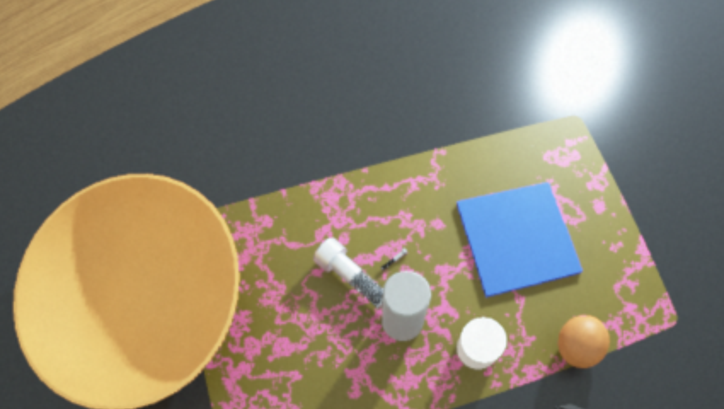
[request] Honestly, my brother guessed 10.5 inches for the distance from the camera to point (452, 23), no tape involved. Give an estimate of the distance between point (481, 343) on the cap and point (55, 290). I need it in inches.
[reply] 14.1 inches
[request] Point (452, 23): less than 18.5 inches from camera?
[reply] Nope
